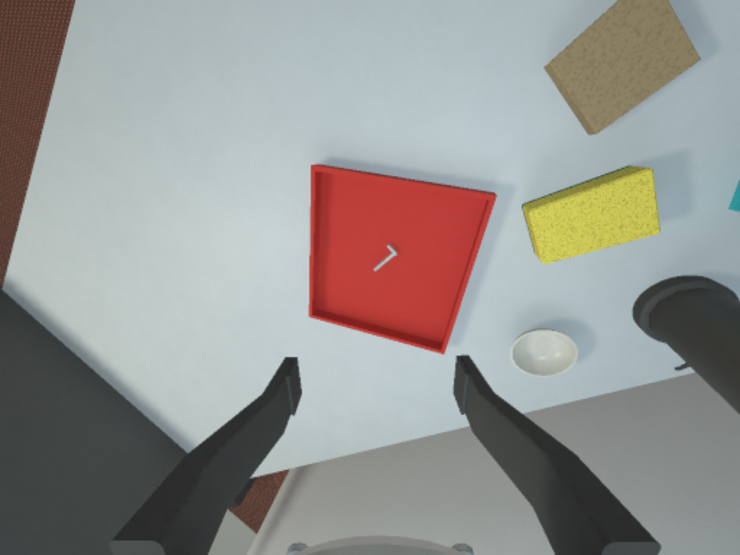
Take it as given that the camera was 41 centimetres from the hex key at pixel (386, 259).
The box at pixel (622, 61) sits 24.8 centimetres from the camera.
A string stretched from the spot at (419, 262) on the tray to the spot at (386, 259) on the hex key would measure 5 centimetres.
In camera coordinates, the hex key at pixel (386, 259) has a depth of 41 centimetres.
